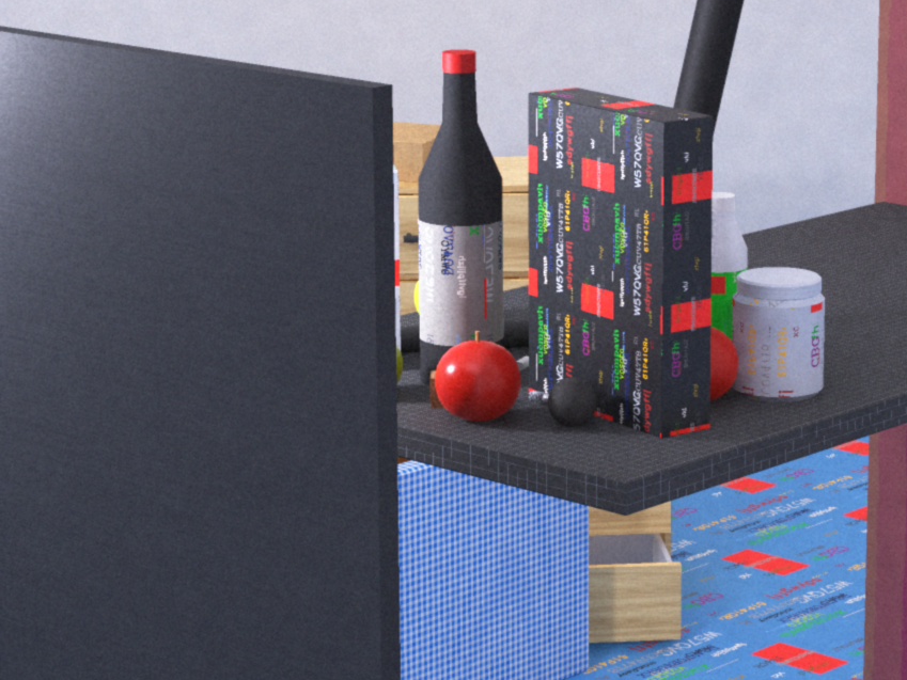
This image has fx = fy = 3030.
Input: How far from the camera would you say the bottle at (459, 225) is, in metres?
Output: 2.7m
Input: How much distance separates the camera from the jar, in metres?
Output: 2.68m
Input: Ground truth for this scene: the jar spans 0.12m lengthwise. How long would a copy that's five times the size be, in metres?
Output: 0.6m
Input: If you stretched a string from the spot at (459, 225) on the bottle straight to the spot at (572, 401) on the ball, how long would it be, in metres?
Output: 0.21m
